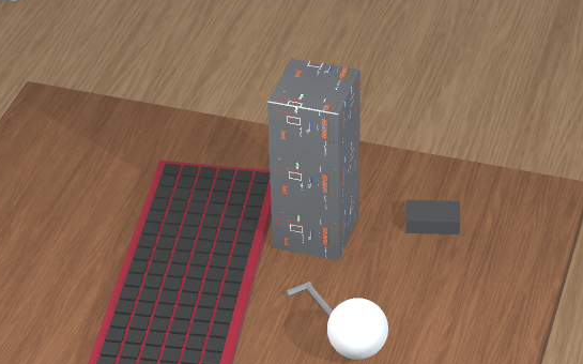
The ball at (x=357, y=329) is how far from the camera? Close to 1.59 m.
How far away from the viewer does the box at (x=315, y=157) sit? I'd estimate 1.66 m.
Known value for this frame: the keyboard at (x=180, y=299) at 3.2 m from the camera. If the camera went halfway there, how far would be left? That comes to 1.6 m.
